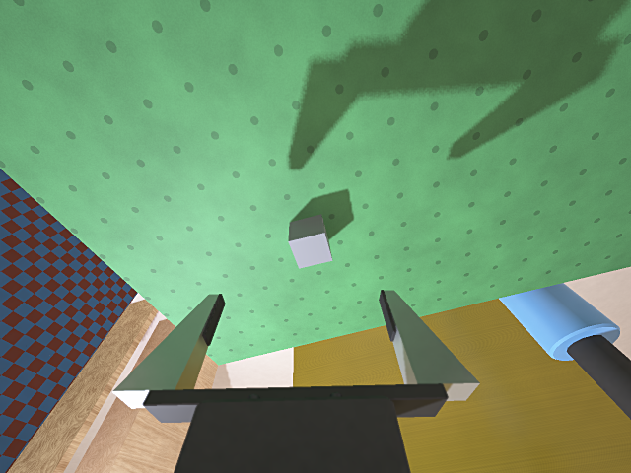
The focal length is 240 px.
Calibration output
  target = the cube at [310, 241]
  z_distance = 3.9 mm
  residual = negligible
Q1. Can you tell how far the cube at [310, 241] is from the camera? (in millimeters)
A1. 3.9 mm can't be right. It looks like about 196 mm.

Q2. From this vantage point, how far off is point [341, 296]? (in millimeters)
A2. ~281 mm.

